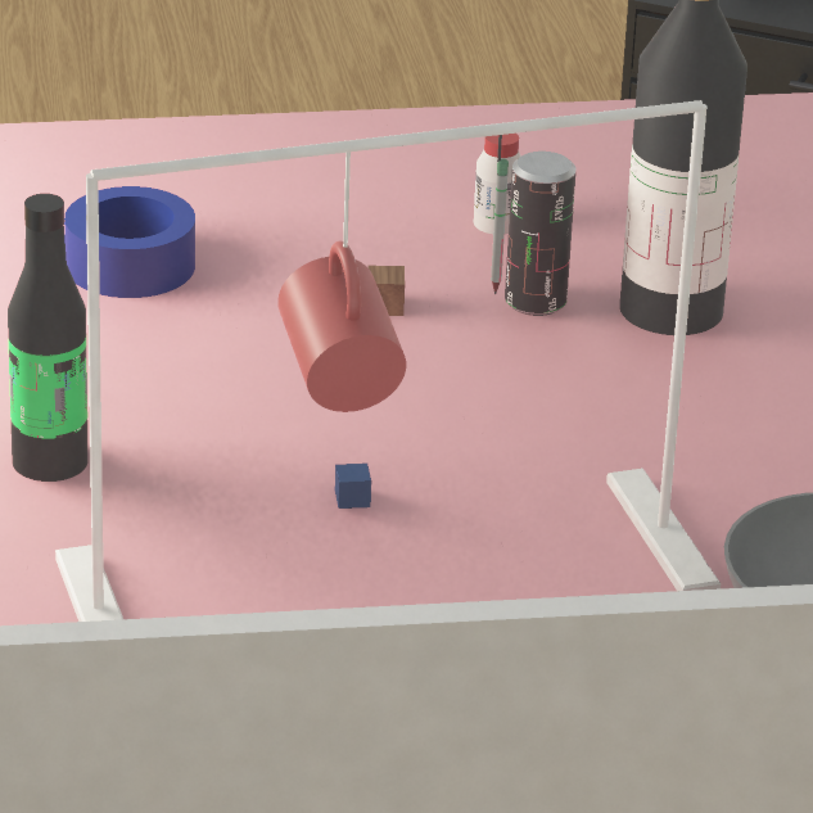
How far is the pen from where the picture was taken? 229cm
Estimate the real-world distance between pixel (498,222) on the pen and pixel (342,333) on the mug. 14cm
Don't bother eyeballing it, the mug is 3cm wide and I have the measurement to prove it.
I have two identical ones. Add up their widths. 6cm
